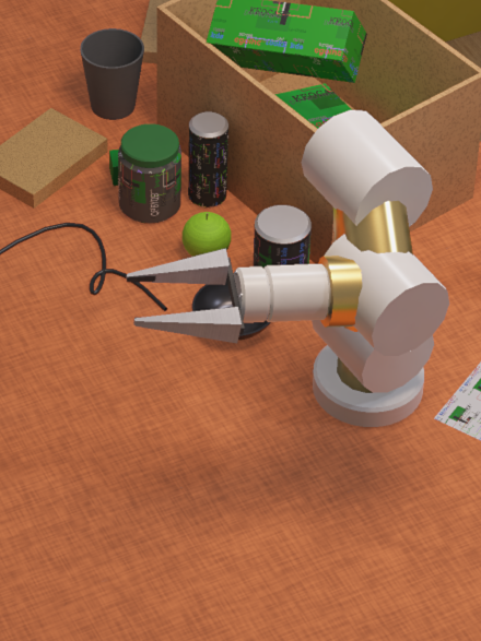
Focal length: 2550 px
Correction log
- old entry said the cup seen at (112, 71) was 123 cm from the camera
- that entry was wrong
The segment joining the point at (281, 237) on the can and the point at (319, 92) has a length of 41 cm.
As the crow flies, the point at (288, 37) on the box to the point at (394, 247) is 54 cm.
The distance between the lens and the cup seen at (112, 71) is 356 cm.
